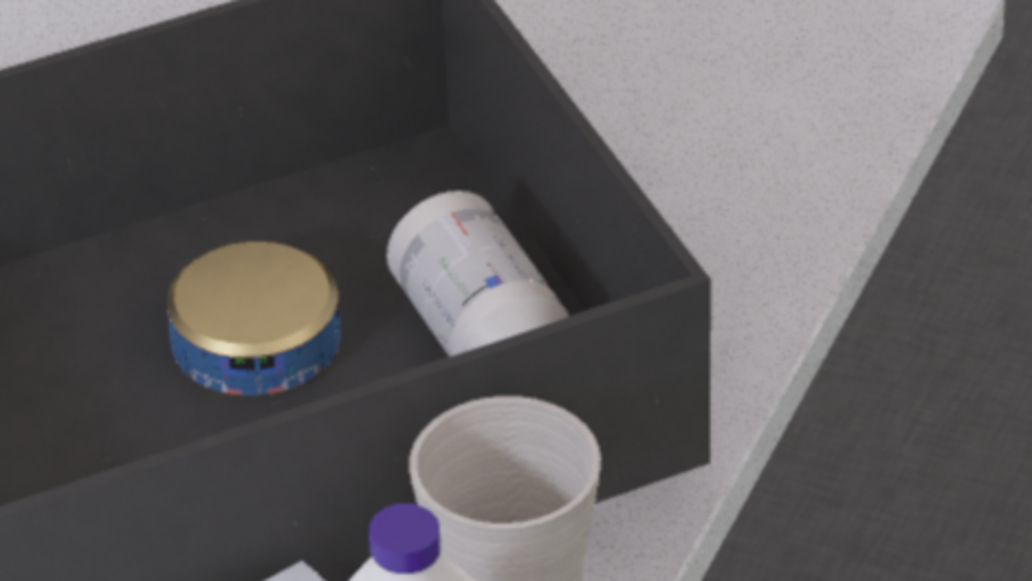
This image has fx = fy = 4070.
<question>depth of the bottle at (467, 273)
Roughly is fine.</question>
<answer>7 feet</answer>
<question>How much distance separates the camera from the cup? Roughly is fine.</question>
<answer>6 feet</answer>
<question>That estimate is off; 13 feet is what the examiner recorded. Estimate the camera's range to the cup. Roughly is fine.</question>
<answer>13 feet</answer>
